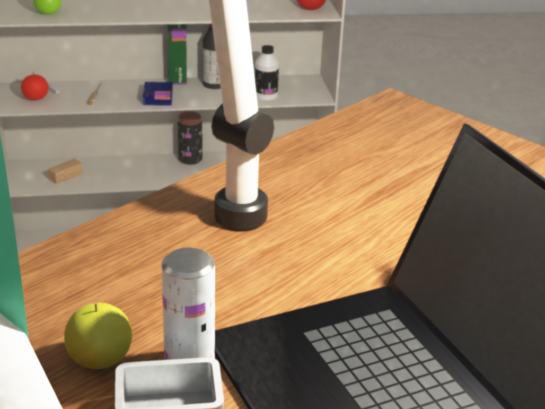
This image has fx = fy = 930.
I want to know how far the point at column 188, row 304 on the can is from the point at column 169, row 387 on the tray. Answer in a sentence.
I get 0.093 metres.
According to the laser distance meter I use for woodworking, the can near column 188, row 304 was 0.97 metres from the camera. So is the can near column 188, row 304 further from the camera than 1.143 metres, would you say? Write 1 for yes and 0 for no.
0
